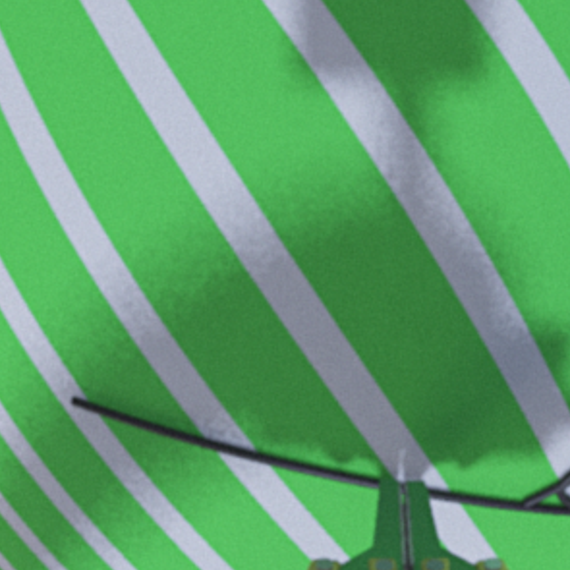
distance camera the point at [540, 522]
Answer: 148 mm
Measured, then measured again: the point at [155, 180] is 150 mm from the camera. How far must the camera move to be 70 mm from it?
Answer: 80 mm
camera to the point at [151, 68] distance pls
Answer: 143 mm
